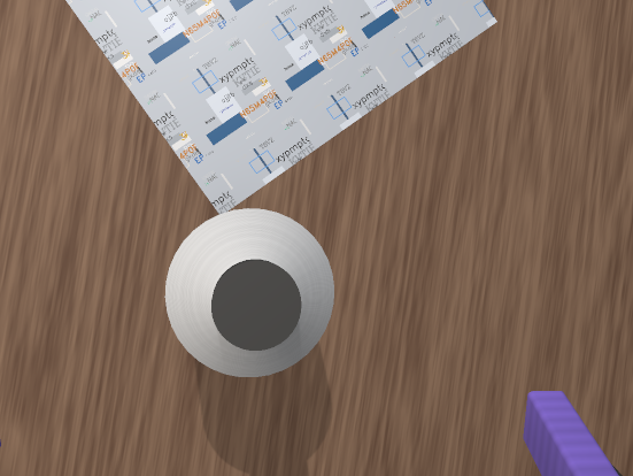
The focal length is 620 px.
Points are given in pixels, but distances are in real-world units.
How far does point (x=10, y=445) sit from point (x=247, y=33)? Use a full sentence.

The segment joining point (x=247, y=33) and point (x=10, y=445) has a length of 270 mm.

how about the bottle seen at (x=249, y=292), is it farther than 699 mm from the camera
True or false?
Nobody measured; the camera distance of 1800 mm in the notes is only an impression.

false

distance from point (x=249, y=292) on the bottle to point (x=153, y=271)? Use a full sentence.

The distance from point (x=249, y=292) on the bottle to point (x=153, y=271) is 166 mm.

